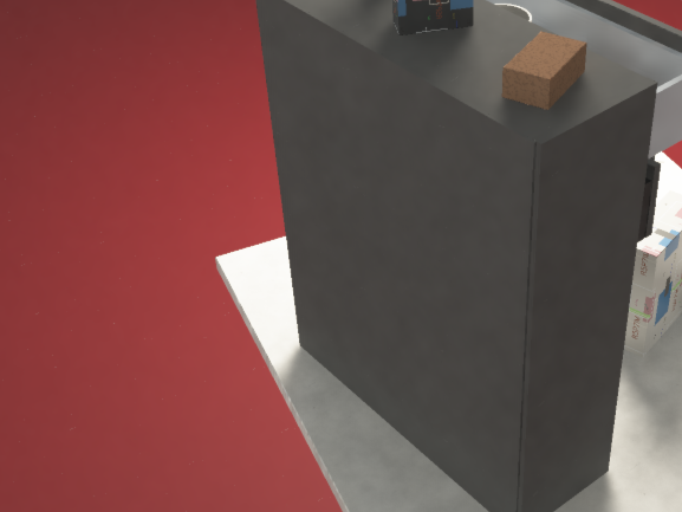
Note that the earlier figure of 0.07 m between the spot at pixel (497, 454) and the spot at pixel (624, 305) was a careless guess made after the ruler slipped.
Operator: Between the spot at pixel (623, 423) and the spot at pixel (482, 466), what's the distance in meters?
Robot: 0.28
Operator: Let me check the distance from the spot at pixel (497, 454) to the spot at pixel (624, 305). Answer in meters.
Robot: 0.26
